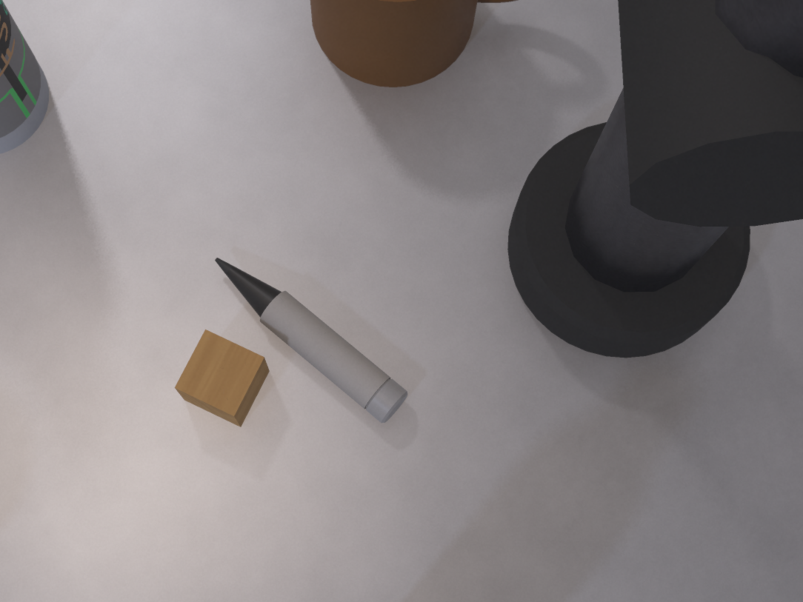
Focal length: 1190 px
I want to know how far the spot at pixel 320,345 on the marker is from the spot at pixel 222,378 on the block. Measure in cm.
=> Roughly 4.5 centimeters.
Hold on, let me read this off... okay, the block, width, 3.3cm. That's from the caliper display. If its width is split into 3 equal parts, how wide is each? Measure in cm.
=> 1.1 centimeters.
